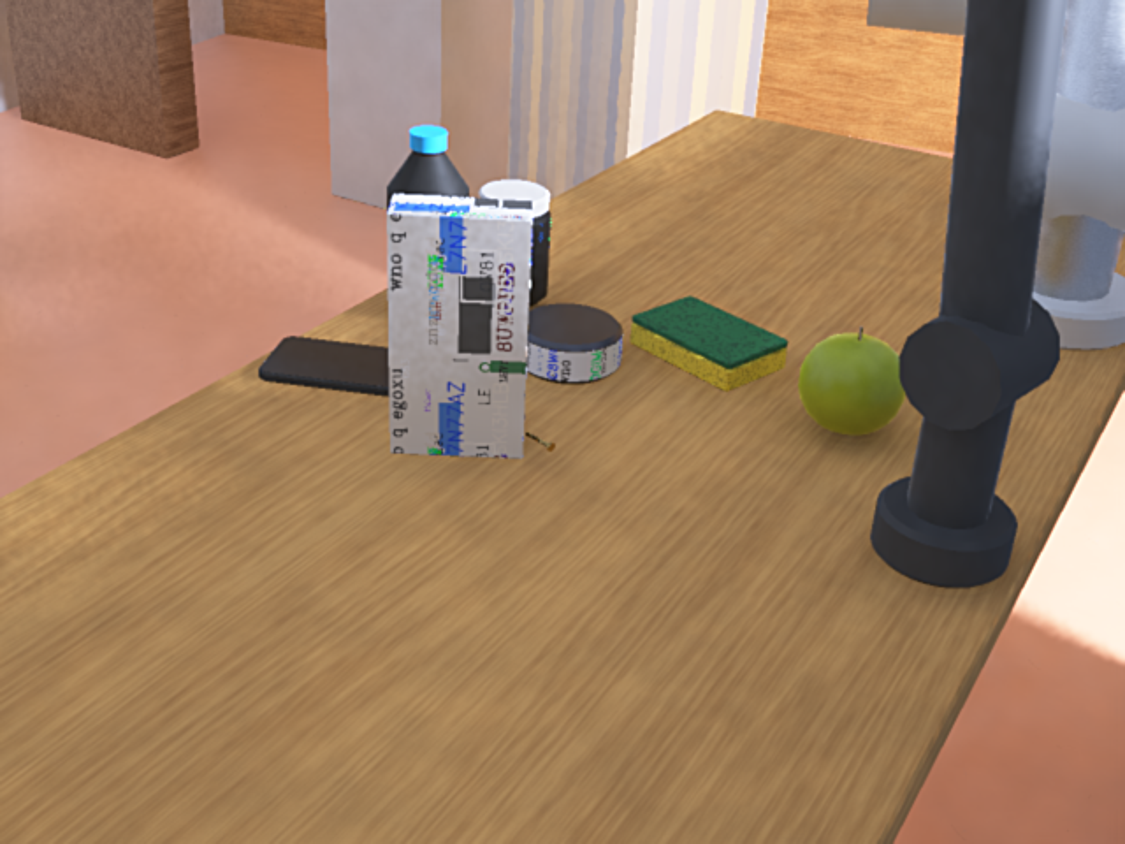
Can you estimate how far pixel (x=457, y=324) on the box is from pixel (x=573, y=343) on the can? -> 161 mm.
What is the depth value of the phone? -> 1090 mm.
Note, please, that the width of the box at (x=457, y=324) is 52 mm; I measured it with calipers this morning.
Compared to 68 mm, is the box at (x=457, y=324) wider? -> No.
